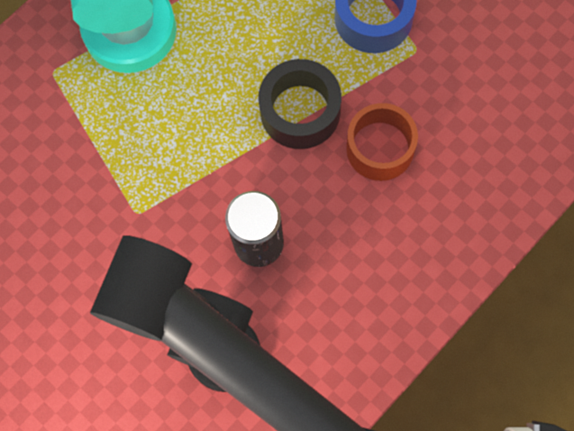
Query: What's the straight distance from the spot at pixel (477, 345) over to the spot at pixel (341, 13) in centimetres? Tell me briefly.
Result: Roughly 85 centimeters.
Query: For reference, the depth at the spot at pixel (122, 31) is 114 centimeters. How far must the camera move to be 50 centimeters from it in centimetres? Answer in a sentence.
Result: It works out to 64 centimeters.
